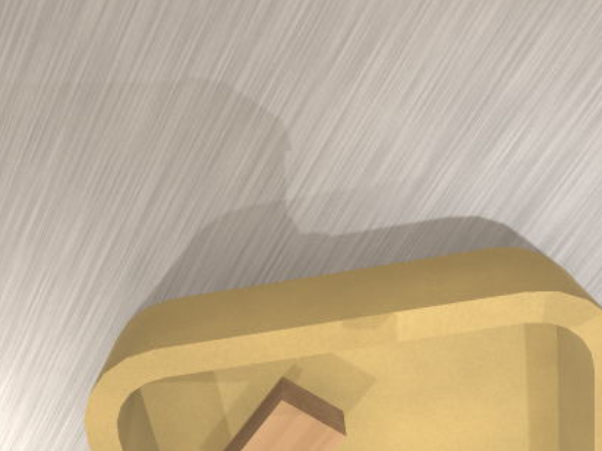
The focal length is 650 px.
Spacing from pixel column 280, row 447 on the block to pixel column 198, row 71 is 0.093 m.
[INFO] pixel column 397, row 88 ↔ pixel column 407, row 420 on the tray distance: 0.087 m
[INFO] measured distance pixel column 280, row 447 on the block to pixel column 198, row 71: 0.093 m
